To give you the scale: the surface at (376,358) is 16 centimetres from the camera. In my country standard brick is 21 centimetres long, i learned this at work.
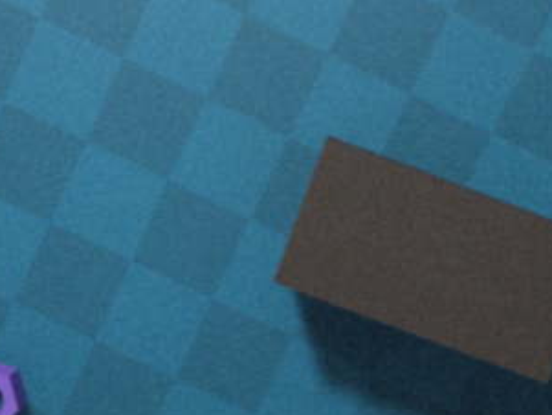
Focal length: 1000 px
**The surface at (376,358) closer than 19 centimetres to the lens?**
Yep

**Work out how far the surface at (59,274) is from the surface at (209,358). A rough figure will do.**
~3 centimetres

